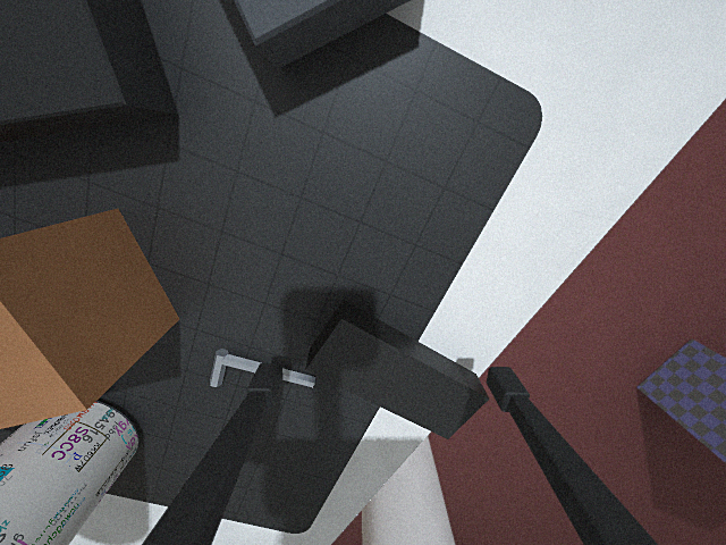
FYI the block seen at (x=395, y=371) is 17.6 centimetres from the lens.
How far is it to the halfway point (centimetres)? 8.8 centimetres
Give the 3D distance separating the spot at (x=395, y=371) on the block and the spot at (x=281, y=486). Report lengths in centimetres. 15.8 centimetres
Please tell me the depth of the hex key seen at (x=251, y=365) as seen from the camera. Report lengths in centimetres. 19.2 centimetres
